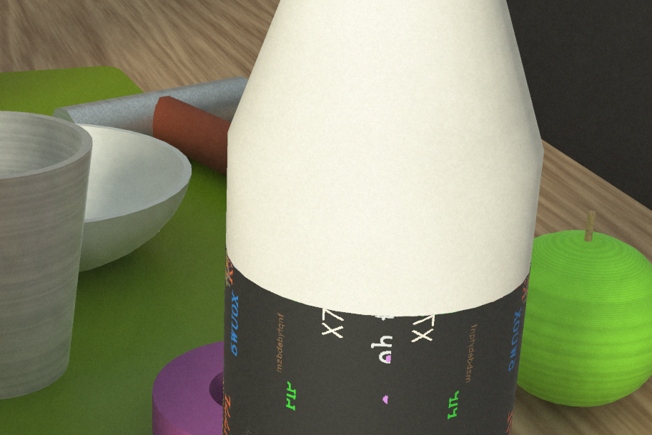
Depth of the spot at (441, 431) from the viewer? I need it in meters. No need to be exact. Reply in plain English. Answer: 0.23 m or so.
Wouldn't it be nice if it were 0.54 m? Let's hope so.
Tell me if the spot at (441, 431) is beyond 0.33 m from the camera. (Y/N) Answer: N.
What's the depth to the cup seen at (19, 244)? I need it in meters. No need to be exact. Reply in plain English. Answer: Estimated at 0.38 m.
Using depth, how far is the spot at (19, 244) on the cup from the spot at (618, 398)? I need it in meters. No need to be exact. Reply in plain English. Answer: Approximately 0.2 m.
